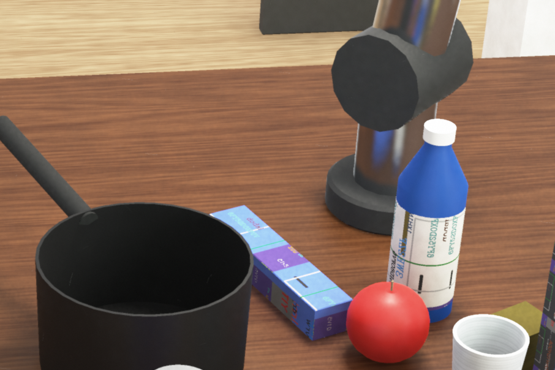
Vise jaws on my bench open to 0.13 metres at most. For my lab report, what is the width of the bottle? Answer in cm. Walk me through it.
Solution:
Depth ≈ 160.0 cm
Endpoints: (394, 215), (462, 224)
Size in pixels = √((462 - 394)² + (224 - 215)²) = 69 px
Focal length ≈ 1660 px
True size = depth × size in pixels / focal length = 160.0 × 69 / 1660 = 6.7 cm
